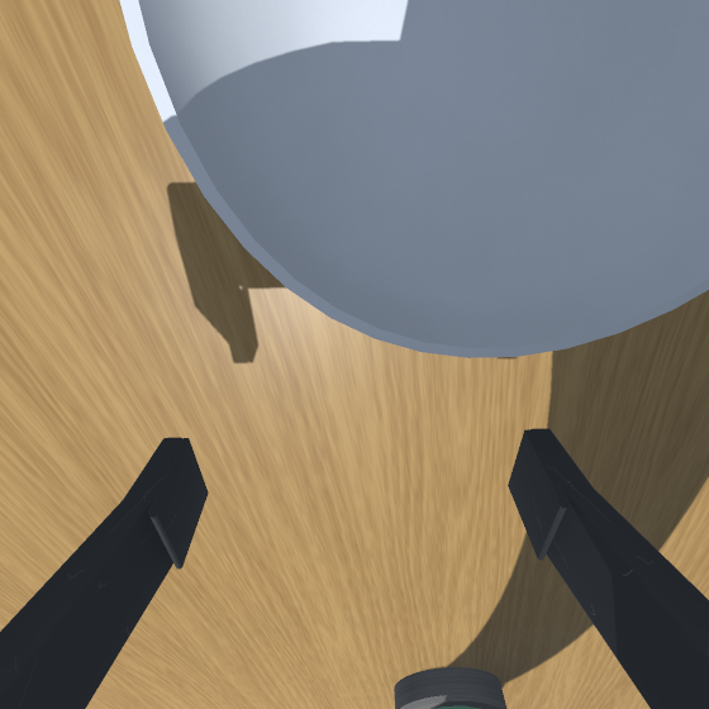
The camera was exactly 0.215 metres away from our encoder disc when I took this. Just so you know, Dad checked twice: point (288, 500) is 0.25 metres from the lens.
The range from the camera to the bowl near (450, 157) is 0.136 metres.
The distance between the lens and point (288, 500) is 0.25 metres.
